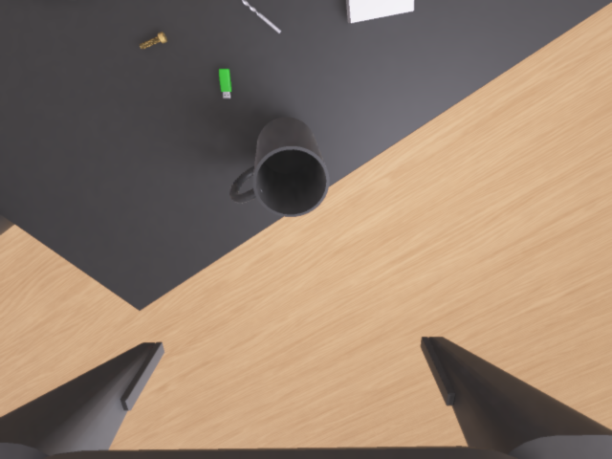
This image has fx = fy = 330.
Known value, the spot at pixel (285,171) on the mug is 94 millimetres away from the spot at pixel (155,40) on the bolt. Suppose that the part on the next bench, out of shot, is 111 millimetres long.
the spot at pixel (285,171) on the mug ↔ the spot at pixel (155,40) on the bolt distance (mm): 94
